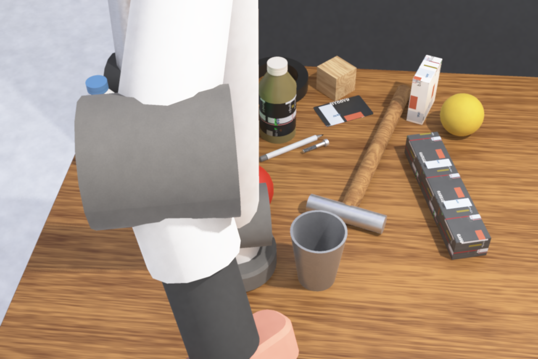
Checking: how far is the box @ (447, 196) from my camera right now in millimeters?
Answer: 996
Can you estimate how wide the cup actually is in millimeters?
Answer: 64
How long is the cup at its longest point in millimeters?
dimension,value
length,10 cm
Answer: 100
